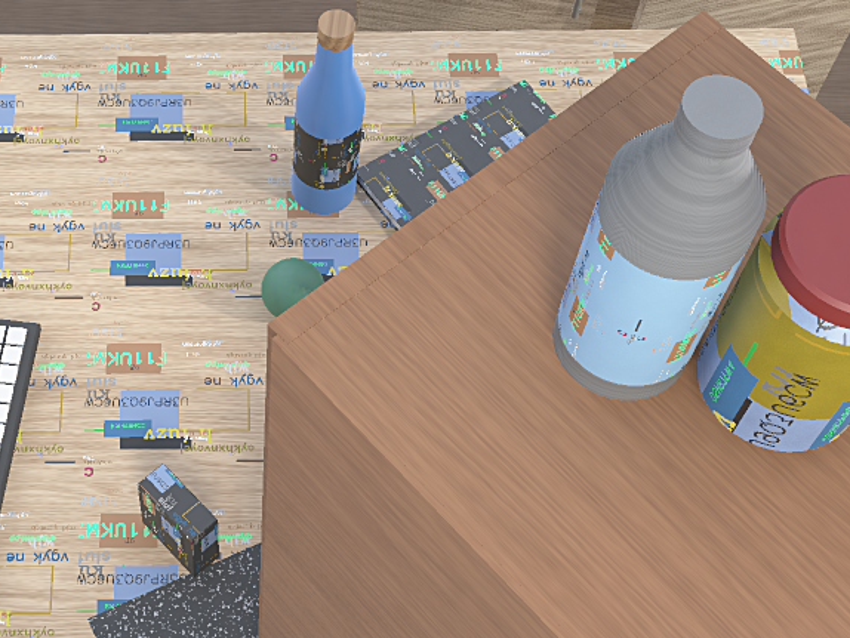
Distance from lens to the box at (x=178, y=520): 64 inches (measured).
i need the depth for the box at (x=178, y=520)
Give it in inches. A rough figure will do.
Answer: 64 inches
